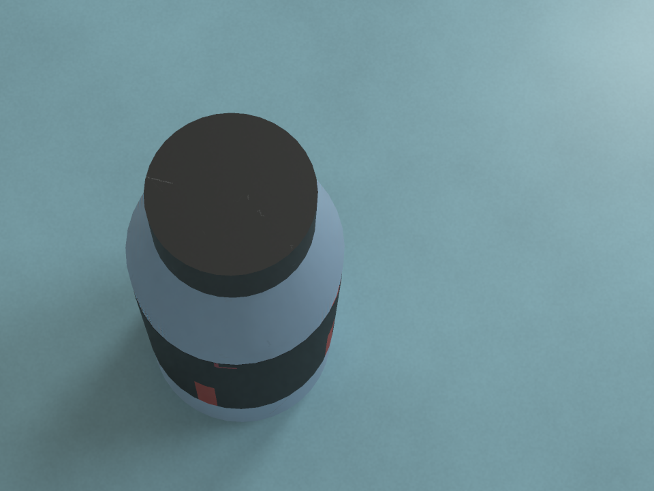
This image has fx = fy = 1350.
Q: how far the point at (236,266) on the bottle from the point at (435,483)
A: 106 mm
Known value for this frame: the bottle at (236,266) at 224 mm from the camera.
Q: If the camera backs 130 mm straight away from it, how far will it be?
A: 354 mm
